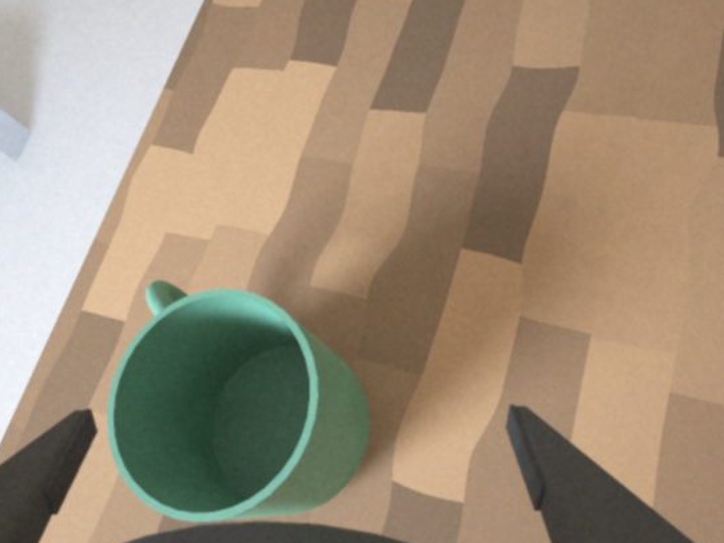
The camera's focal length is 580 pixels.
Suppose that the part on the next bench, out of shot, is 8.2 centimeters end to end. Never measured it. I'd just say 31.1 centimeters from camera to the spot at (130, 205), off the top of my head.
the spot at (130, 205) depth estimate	39.3 centimeters
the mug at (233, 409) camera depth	32.1 centimeters
